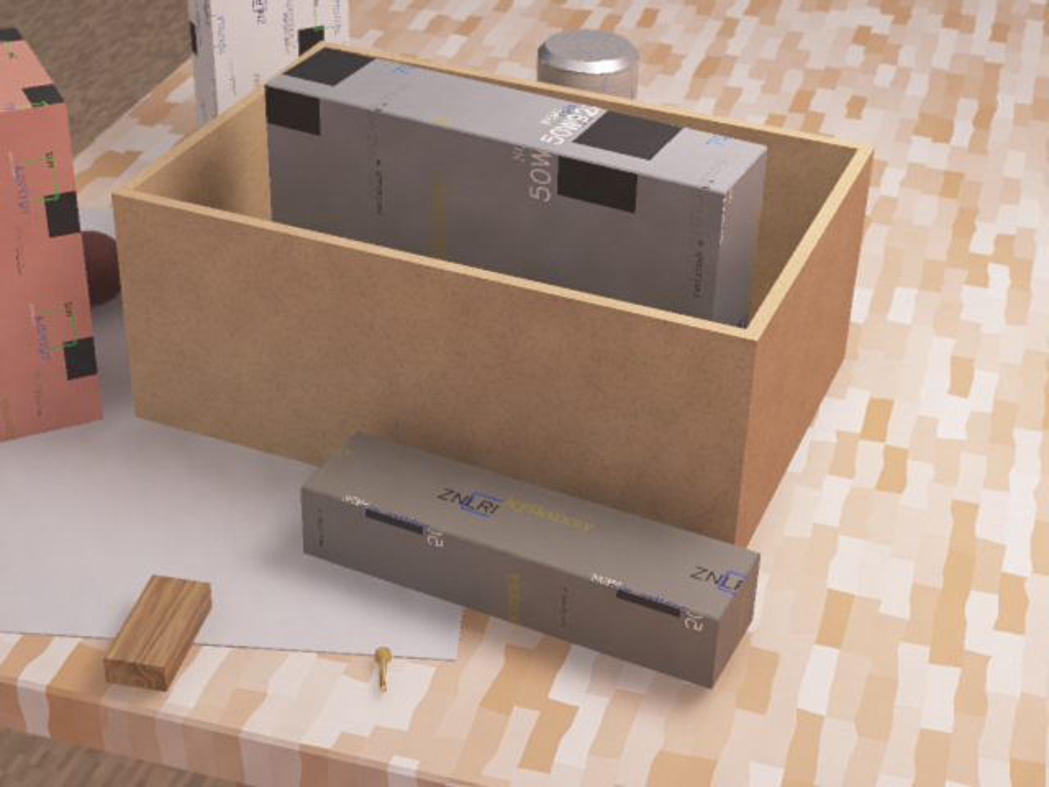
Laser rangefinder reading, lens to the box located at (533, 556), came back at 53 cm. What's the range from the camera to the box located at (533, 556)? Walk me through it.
Distance from the camera ≈ 53.0 cm (your figure)
Answer: 53.0 cm
